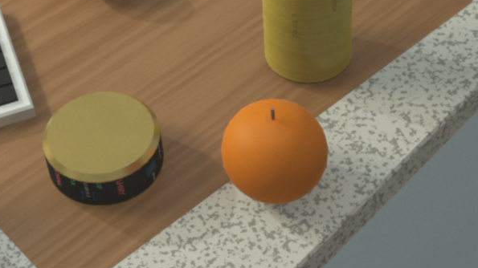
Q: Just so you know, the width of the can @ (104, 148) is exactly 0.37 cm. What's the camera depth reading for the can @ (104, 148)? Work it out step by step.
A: 0.37 cm can't be right, so I'll go by the picture.
Real span ≈ 8.3 cm
Endpoints: (45, 157), (161, 140)
Span in the image = sqrt((161 - 45)^2 + (157 - 140)^2) = 117 px
Focal length ≈ 1160 px
Distance from the camera = focal length * real span / span in the image = 1160 * 8.3 / 117 = 82.3 cm
